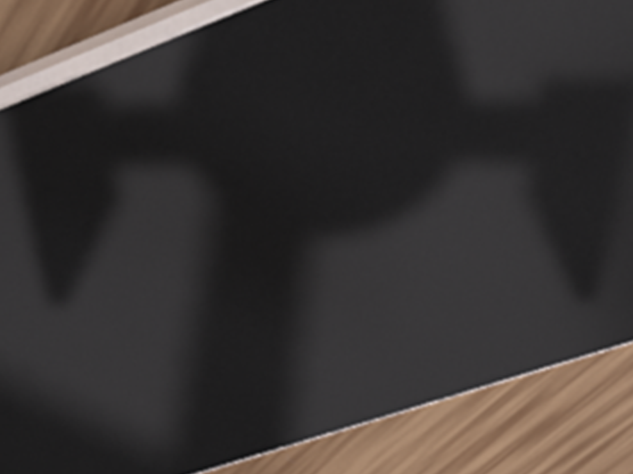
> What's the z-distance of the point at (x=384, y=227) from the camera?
About 4.7 in.
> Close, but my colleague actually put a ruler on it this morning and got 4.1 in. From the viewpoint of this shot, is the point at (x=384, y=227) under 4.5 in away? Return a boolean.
True
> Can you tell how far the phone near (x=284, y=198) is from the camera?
About 4 in.
